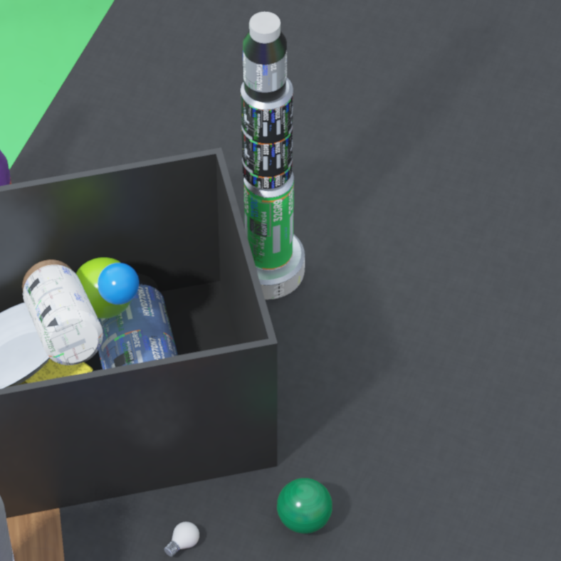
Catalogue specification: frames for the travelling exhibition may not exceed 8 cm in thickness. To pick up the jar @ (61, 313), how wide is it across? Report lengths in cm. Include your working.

Depth ≈ 217.4 cm
Edge pixels: (34, 324), (88, 300)
Size in pixels = √((88 - 34)² + (324 - 300)²) = 59 px
Focal length ≈ 2170 px
Actual size = depth · size in pixels / focal length = 217.4 · 59 / 2170 = 5.9 cm
